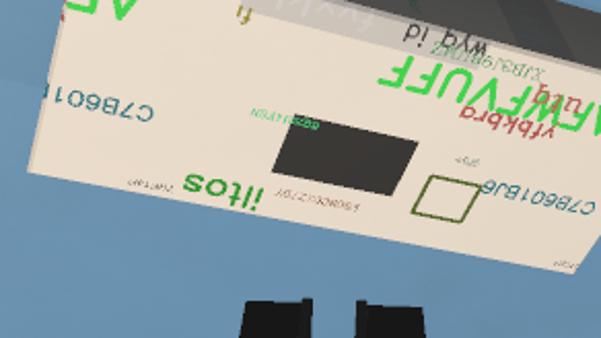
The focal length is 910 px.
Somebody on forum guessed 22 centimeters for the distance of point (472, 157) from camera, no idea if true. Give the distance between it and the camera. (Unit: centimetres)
19.1 centimeters

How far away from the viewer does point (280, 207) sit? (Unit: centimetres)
19.7 centimeters

